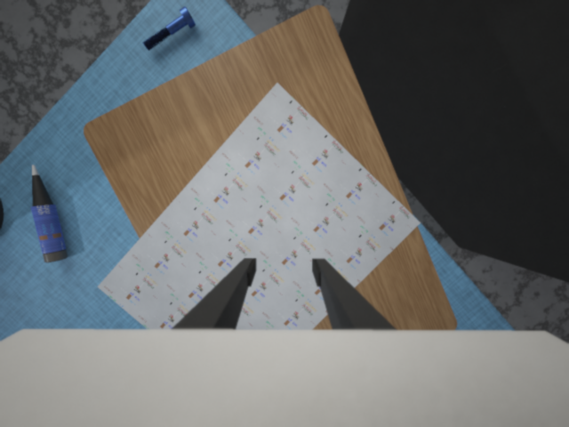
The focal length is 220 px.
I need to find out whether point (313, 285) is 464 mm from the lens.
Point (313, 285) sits 243 mm from the camera.
